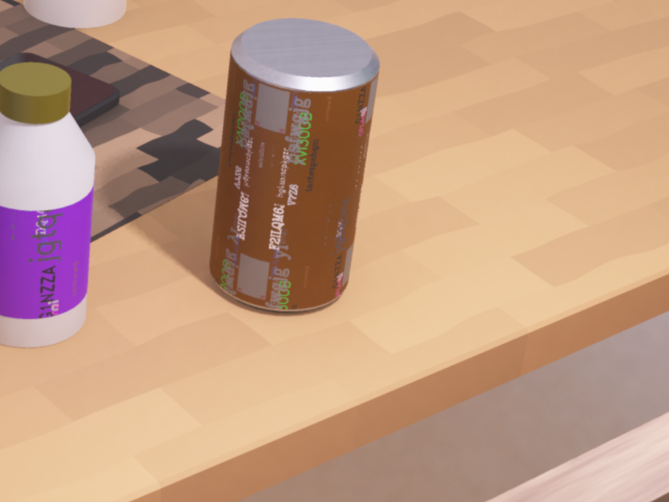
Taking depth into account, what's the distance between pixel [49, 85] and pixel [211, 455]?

16.6 centimetres

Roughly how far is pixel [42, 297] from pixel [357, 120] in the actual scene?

15.6 centimetres

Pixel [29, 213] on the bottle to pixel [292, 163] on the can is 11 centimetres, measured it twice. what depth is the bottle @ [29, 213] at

73.9 centimetres

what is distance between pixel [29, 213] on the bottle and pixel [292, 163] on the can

11 centimetres

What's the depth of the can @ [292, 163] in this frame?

77.4 centimetres

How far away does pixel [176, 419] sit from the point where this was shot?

74.6 centimetres

